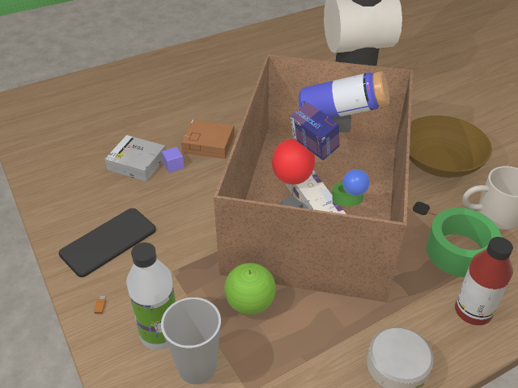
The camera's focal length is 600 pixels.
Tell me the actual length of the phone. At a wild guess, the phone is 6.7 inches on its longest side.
5.8 inches
